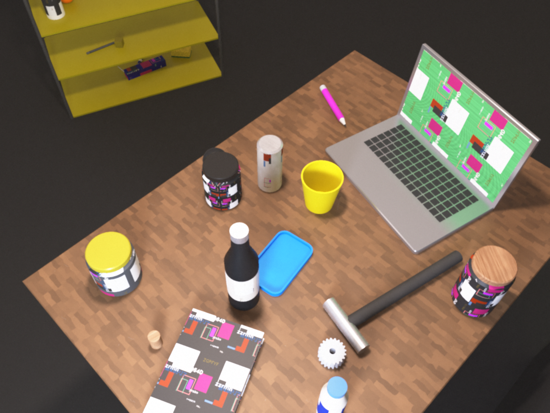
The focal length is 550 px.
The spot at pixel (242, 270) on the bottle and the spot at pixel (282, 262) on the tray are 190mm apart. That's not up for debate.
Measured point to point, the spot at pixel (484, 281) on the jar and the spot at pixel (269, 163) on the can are 461mm apart.
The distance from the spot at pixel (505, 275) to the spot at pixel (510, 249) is 211mm.
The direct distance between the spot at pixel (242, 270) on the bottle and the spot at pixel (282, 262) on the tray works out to 190mm.
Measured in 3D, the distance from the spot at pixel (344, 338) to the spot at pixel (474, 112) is 526mm.
